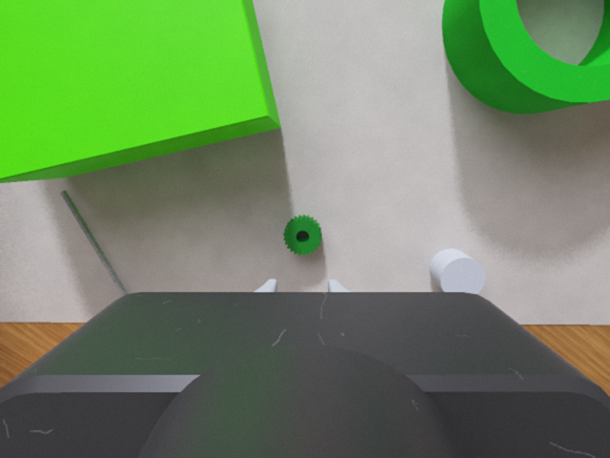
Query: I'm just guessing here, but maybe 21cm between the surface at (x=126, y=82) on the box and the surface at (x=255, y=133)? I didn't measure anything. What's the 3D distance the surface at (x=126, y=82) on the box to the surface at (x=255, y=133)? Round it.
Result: 8cm.
